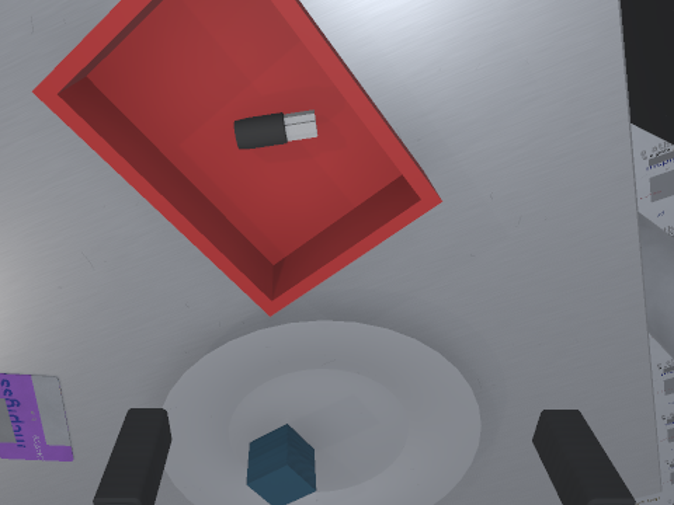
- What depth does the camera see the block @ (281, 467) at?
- 33.6 centimetres
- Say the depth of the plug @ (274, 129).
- 24.2 centimetres
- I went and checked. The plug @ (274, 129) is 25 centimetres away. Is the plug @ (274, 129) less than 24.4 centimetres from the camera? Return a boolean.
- false
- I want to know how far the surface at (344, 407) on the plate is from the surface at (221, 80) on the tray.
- 24 centimetres
